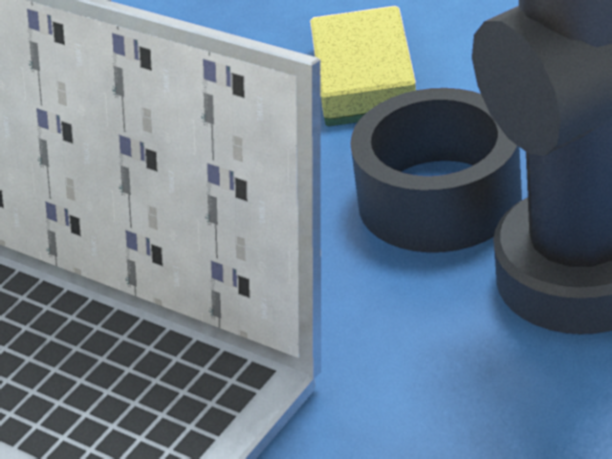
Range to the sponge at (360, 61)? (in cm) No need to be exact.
111
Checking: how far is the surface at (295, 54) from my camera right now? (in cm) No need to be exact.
83
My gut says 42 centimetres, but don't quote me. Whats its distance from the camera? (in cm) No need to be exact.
83
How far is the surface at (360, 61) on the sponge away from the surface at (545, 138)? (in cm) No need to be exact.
29
